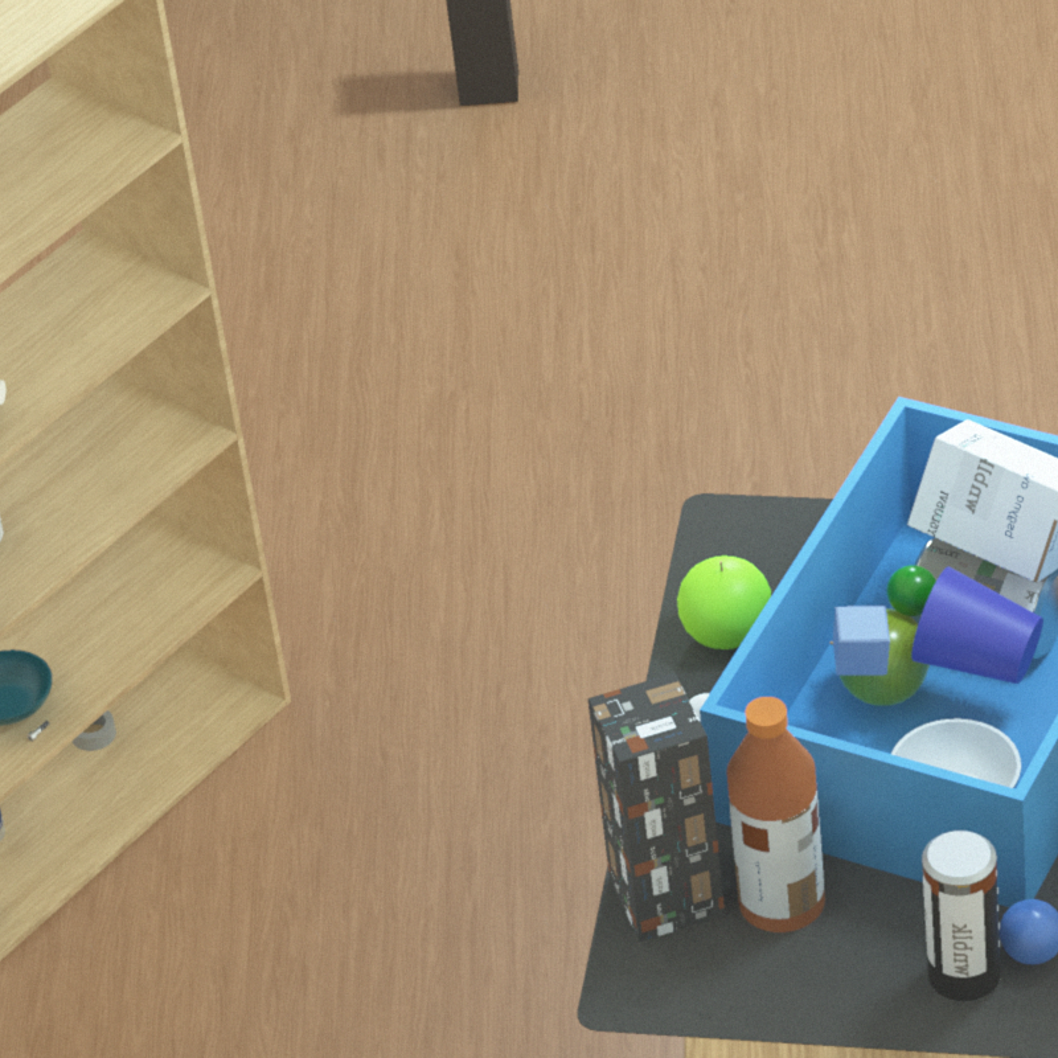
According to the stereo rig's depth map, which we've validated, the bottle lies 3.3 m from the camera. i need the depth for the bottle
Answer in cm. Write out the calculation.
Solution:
Depth = 330.0 cm (given)
Answer: 330.0 cm
